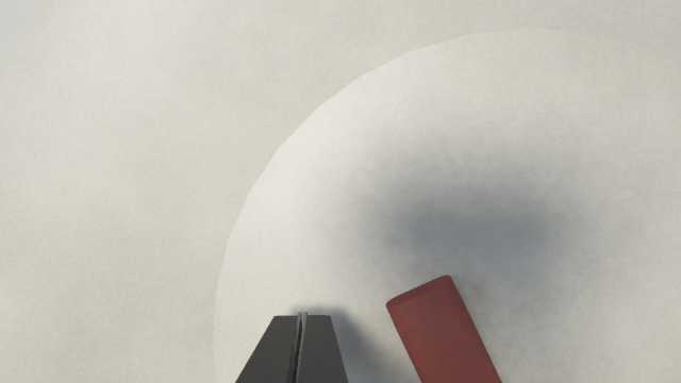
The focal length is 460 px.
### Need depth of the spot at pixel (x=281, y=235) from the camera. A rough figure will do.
The distance from the camera to the spot at pixel (x=281, y=235) is 11 centimetres.

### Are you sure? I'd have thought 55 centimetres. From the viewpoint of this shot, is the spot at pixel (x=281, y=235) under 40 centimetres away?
Yes.

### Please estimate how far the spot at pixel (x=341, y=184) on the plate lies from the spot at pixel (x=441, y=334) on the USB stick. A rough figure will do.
The vector from the spot at pixel (x=341, y=184) on the plate to the spot at pixel (x=441, y=334) on the USB stick has a length of 4 centimetres.

